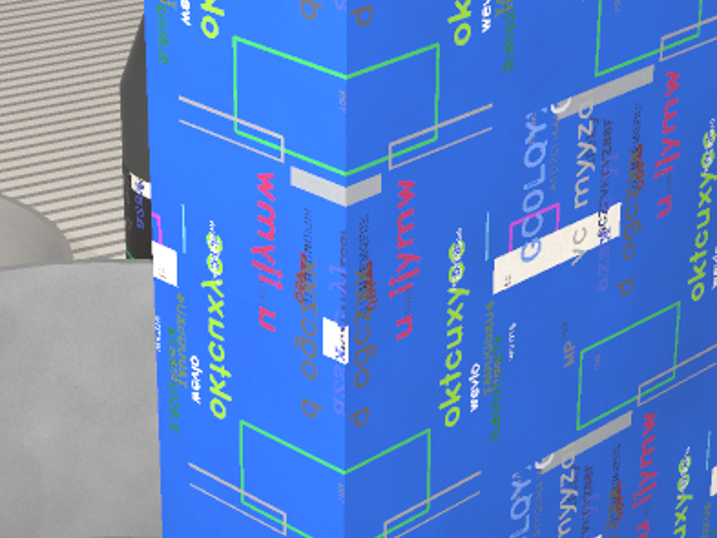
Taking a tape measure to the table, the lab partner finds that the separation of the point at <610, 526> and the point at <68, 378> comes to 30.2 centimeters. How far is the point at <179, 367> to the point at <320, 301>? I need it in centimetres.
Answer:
It comes to 6.5 centimetres.
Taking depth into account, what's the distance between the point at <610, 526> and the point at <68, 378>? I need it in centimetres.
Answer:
I get 30.2 centimetres.
